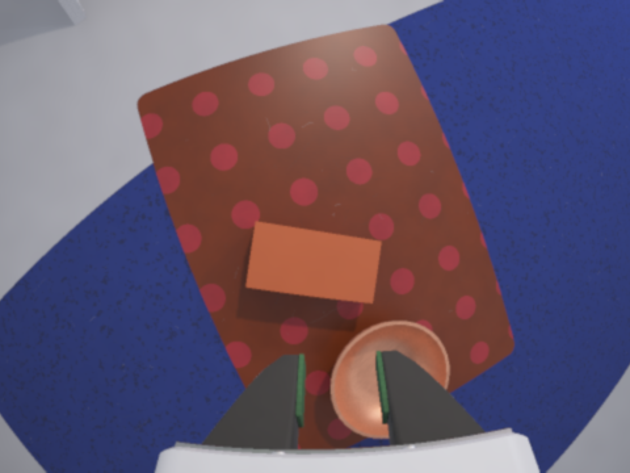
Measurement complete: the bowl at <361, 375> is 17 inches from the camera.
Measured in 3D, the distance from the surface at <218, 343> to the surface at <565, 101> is 27.2 inches.
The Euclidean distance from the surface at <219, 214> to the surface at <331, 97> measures 8 inches.
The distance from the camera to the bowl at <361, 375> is 17 inches.
